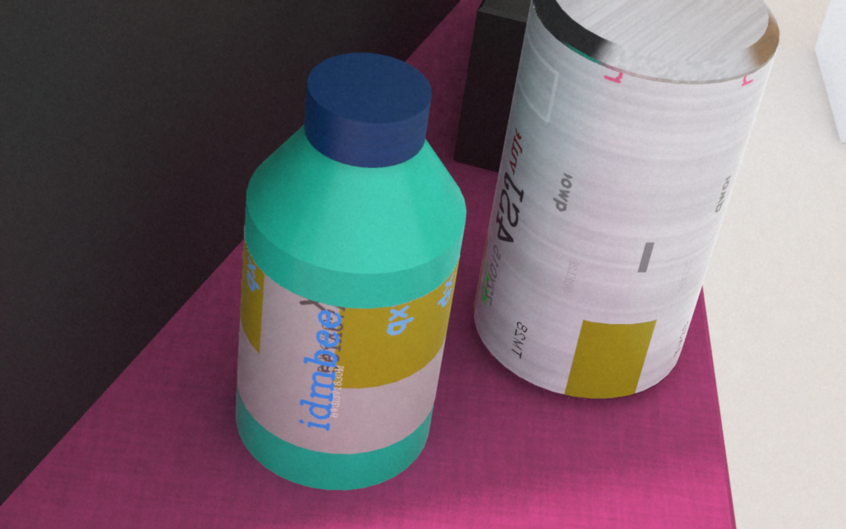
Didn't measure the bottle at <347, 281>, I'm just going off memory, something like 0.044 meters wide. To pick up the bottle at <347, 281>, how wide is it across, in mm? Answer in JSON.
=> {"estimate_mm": 55}
